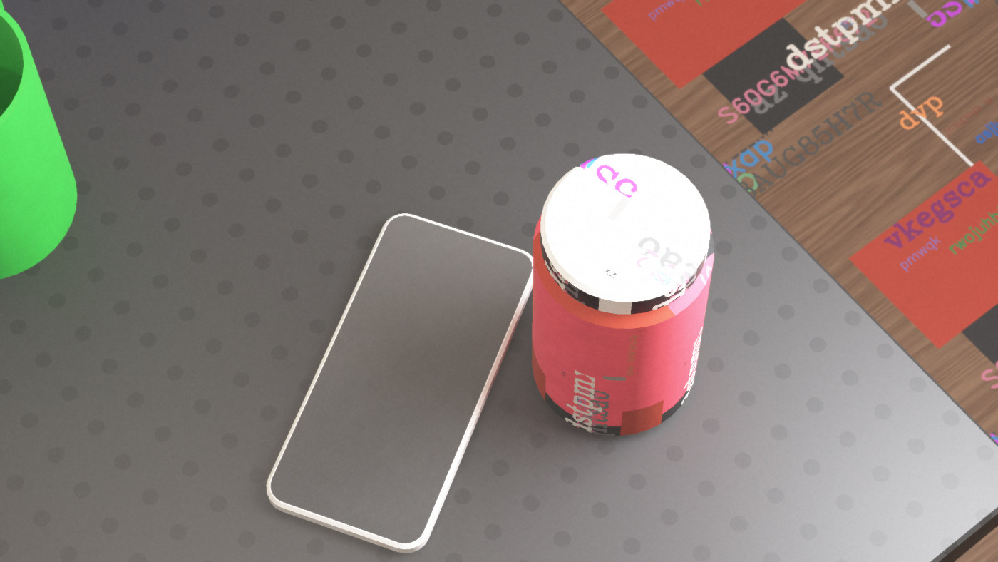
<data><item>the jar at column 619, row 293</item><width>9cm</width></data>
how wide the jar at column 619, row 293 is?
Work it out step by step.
Real span = 9.0 cm (as stated)
Answer: 9.0 cm
